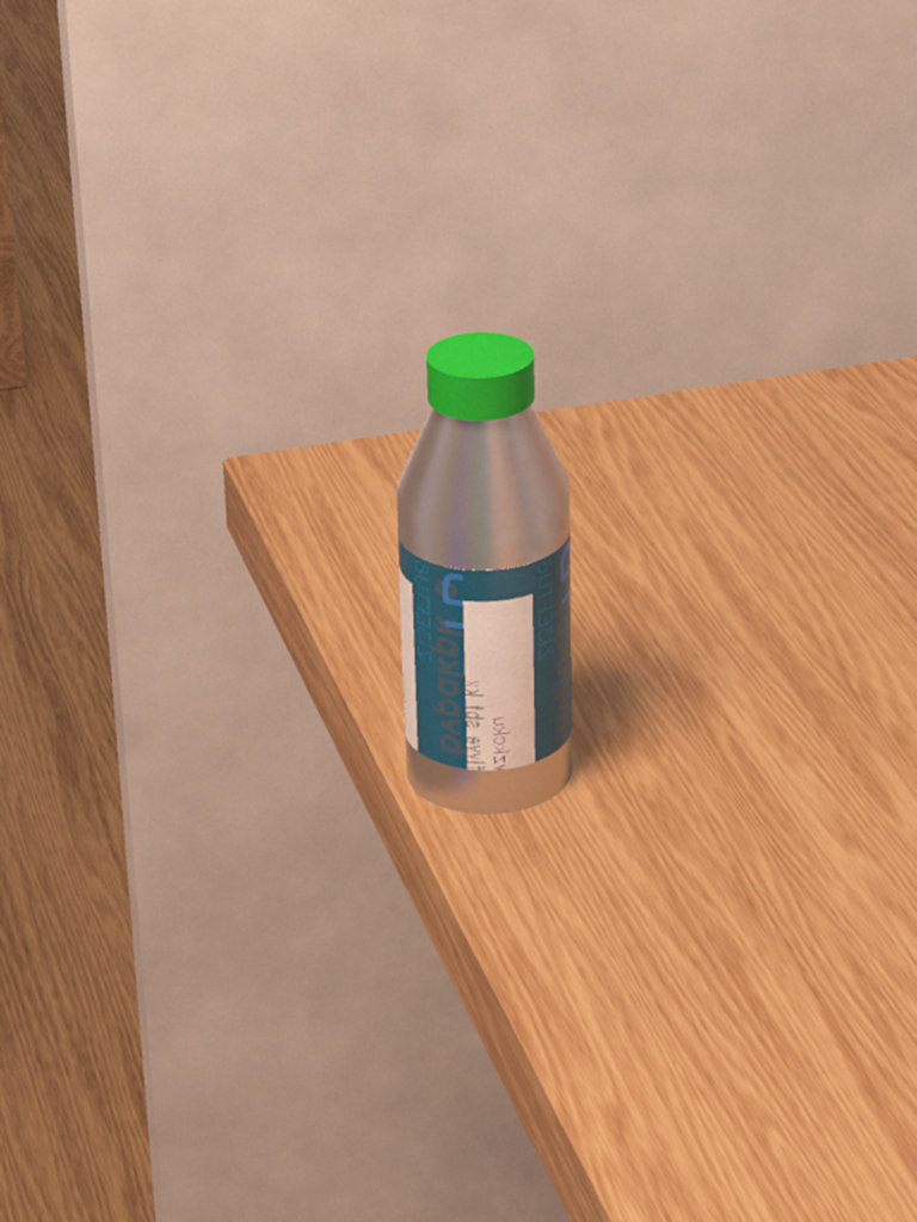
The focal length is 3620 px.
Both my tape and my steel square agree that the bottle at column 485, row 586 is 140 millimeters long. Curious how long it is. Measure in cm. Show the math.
Real span = 14.0 cm, as given
So the length is 14.0 cm.
